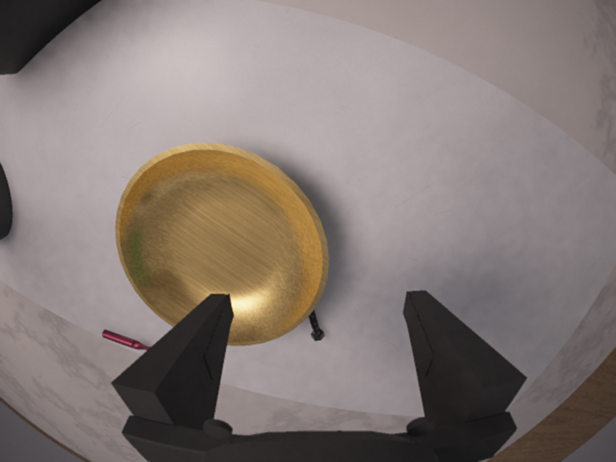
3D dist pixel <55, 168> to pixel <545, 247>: 34.2 centimetres
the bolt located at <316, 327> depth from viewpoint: 18.5 centimetres
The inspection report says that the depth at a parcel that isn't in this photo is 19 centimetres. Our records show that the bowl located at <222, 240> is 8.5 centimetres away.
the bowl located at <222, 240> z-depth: 8.5 centimetres
